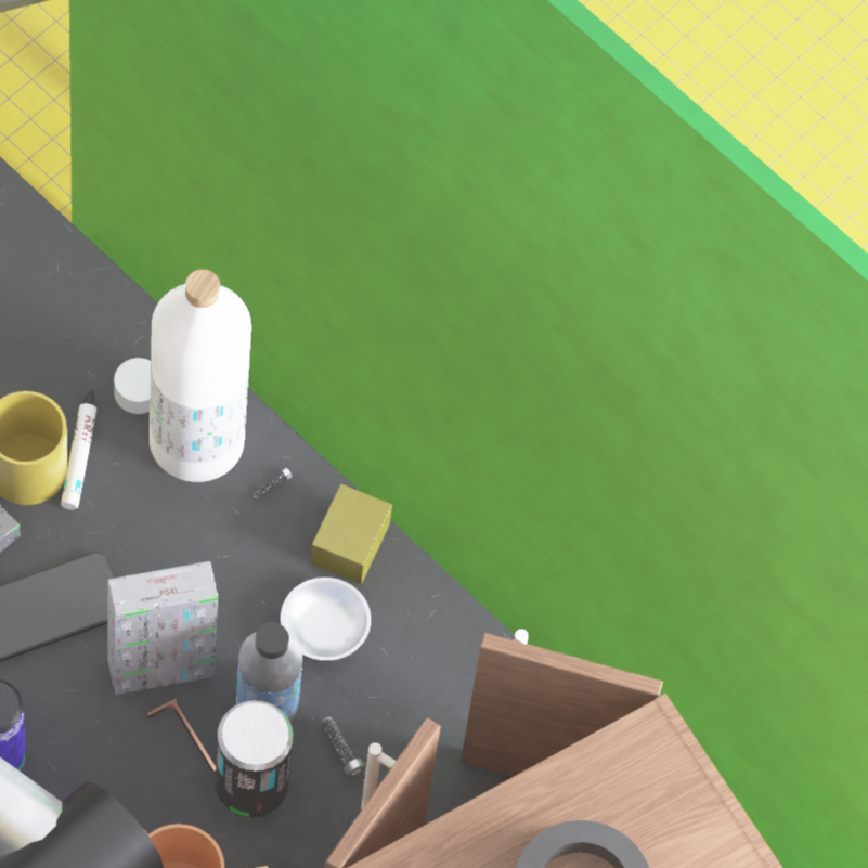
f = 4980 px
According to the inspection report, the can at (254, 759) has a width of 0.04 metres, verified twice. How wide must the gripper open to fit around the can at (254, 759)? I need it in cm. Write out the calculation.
True span = 4.0 cm (given)
No estimate is needed, so the answer is 4.0 cm.
